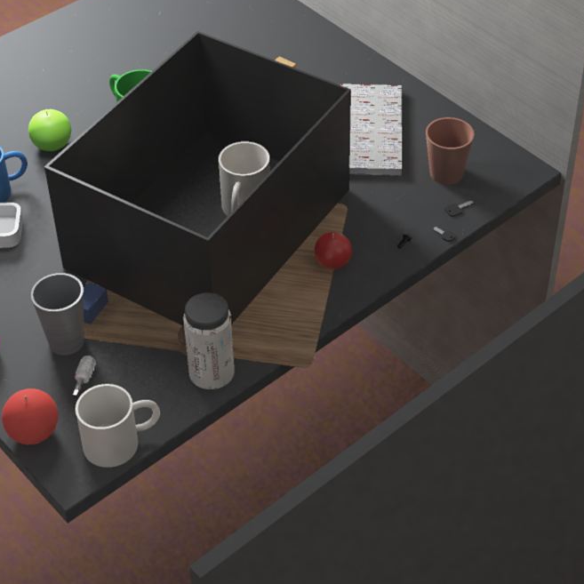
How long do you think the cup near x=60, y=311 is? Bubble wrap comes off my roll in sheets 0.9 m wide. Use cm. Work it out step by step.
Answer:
Distance: about 208.5 cm
Edge pixels: (56, 274), (58, 354)
Size in pixels = sqrt((58 - 56)^2 + (354 - 274)^2) = 80 px
Focal length: about 1390 px
True size = distance * size in pixels / focal length = 208.5 * 80 / 1390 = 12.0 cm
